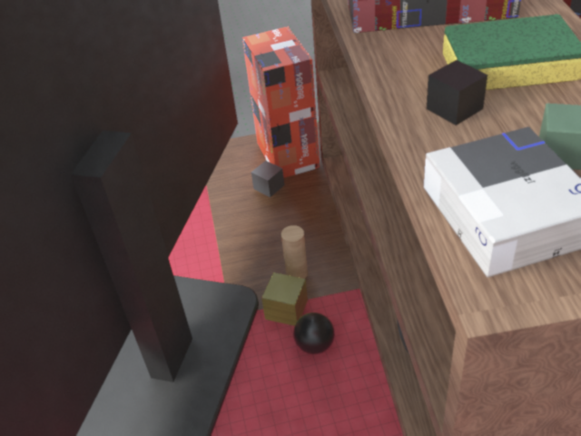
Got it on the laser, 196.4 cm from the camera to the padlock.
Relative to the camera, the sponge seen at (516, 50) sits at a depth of 53 cm.
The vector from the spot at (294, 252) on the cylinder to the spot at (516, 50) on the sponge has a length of 32.8 cm.
